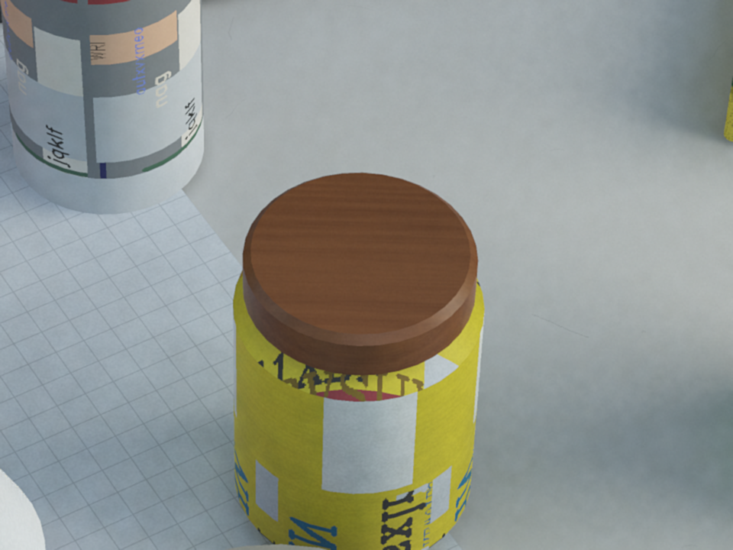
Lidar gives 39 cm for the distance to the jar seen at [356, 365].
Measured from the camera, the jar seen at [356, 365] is 39 cm away.
